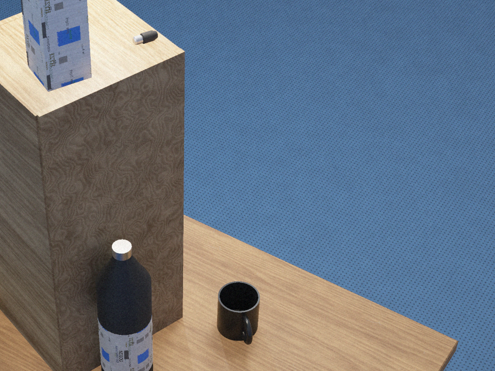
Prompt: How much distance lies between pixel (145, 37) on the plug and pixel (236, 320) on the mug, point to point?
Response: Around 1.8 ft.

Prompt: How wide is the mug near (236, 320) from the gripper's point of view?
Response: Close to 0.2 ft.

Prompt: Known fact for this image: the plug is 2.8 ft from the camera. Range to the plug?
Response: The depth is 2.8 ft.

